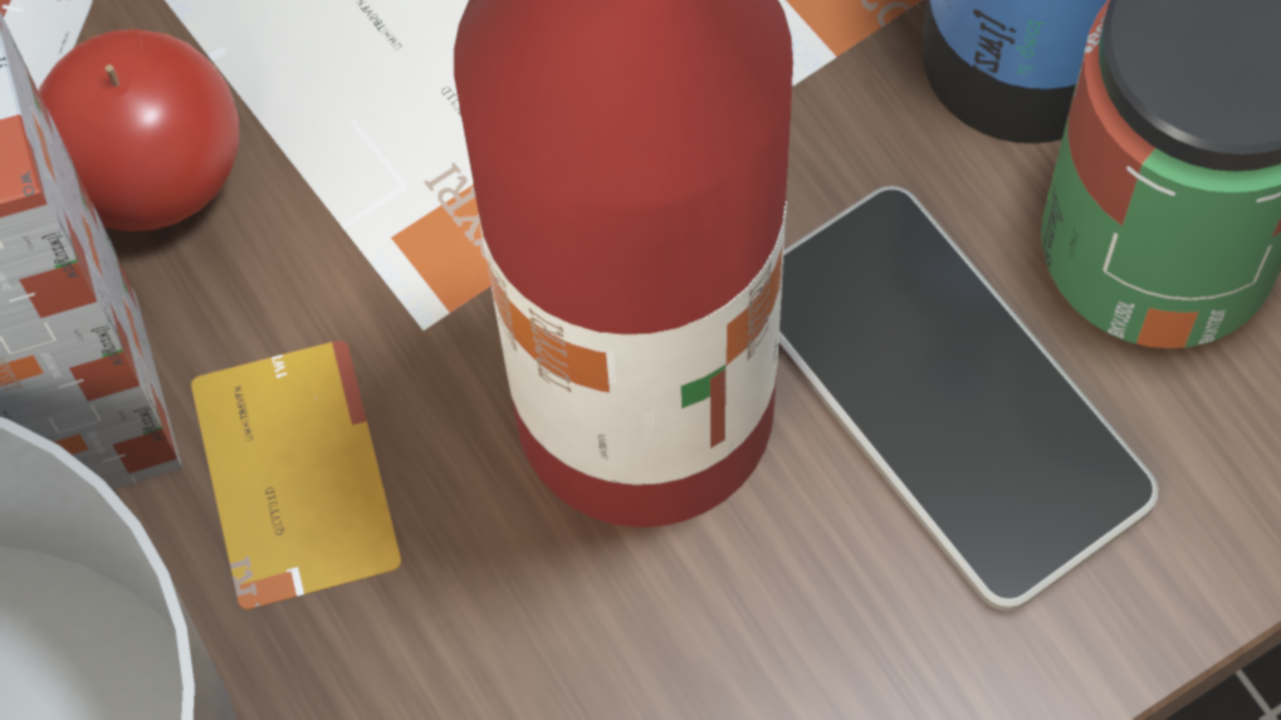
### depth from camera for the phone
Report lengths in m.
0.863 m

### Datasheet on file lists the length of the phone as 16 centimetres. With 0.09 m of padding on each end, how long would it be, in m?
0.34 m

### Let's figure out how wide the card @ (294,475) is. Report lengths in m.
0.058 m

